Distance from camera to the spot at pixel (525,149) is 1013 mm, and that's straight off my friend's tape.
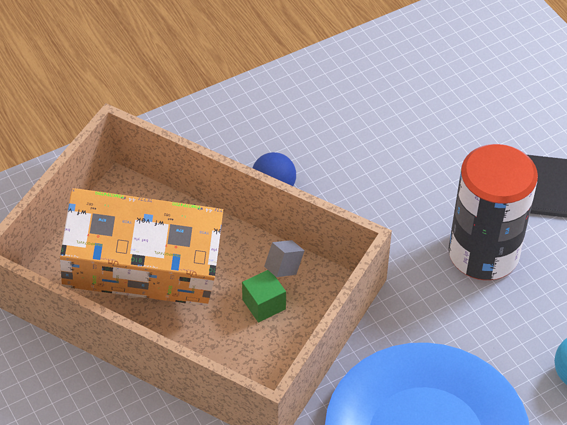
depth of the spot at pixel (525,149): 1013 mm
